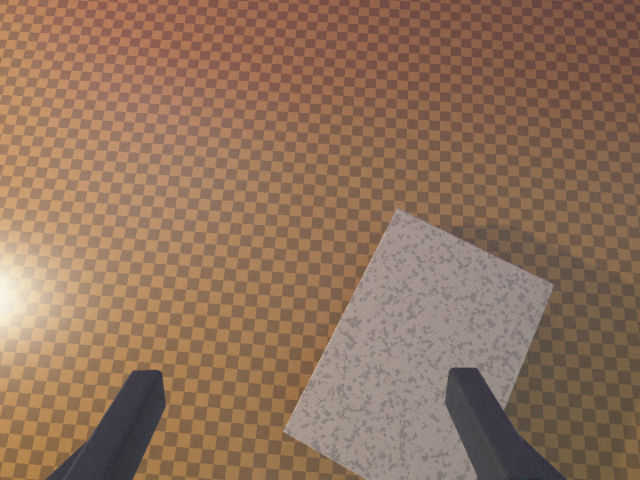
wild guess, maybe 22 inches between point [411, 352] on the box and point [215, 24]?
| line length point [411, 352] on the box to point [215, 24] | 16 inches |
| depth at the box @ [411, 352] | 13 inches |
